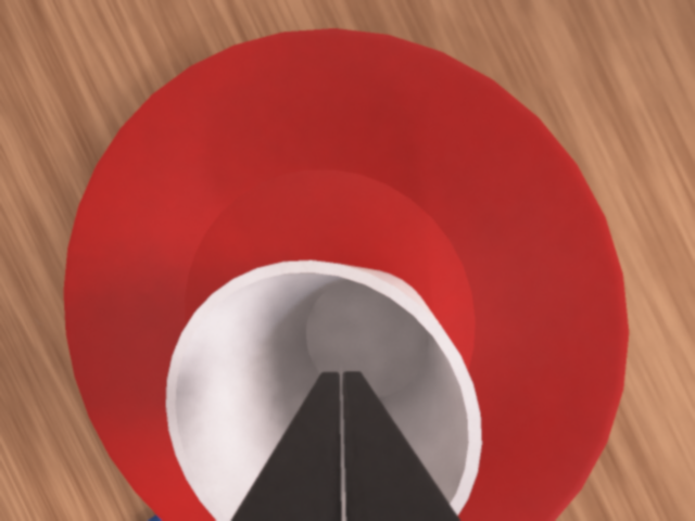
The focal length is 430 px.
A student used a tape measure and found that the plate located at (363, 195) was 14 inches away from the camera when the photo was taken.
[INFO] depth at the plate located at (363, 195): 14 inches
